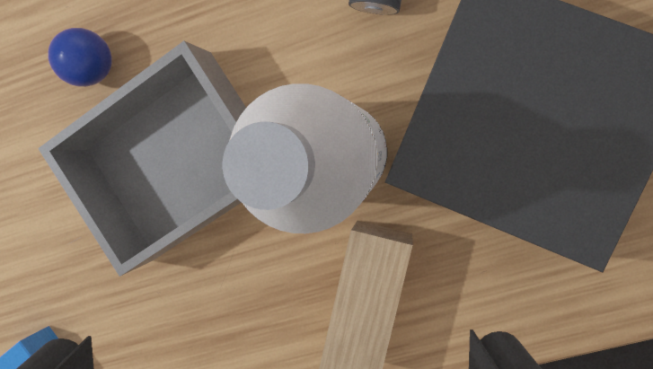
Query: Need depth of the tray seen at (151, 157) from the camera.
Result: 38.3 cm.
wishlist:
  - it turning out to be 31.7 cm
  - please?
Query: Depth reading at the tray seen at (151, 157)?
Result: 38.3 cm.
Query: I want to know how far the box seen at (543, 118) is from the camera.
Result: 29.2 cm.
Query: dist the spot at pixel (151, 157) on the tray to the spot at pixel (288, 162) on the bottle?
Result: 23.5 cm.
